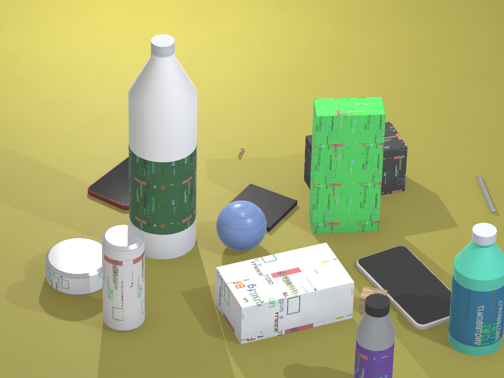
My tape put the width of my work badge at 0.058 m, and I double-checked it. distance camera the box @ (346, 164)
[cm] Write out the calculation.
True size ≈ 9.4 cm
Edge pixels: (311, 163), (382, 166)
Size in pixels = √((382 − 311)² + (166 − 163)²) = 71 px
Focal length ≈ 2650 px
Depth = focal length × true size / size in pixels = 2650 × 9.4 / 71 = 350.8 cm
